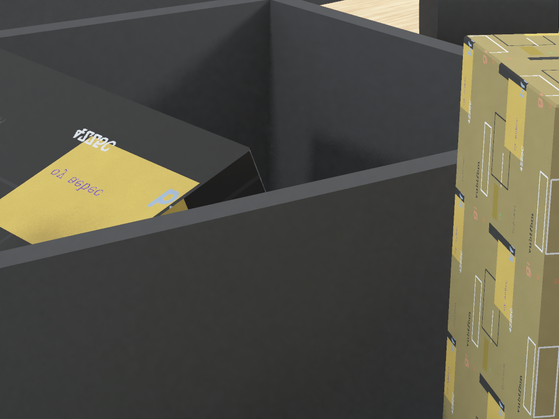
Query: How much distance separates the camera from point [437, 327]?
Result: I'd estimate 73 centimetres.
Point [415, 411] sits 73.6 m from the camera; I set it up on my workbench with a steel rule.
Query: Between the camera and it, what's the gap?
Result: That 73.6 m doesn't fit this picture. I'd estimate 73.6 centimetres.
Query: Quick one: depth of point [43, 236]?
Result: 69 centimetres from the camera.
